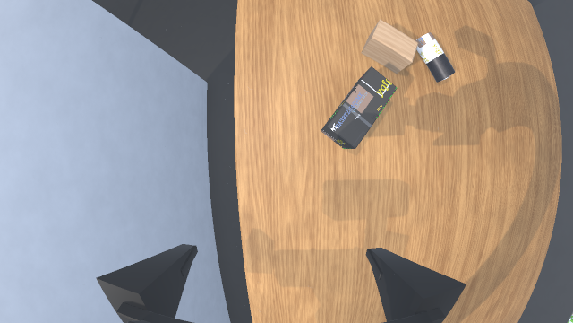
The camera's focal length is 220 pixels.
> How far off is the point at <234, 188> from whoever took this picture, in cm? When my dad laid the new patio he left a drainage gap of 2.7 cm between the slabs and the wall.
Approximately 100.8 cm
